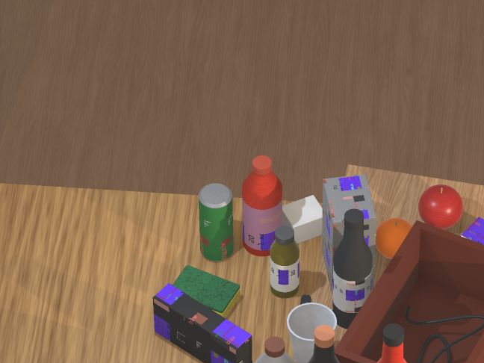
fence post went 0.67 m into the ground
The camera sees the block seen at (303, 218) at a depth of 4.79 m.
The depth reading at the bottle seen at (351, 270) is 4.59 m.
